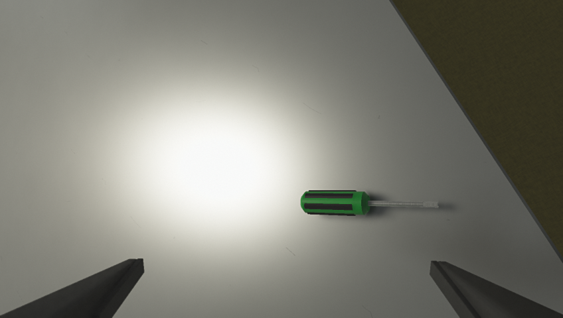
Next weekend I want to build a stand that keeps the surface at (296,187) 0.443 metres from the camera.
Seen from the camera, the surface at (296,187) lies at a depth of 0.317 metres.
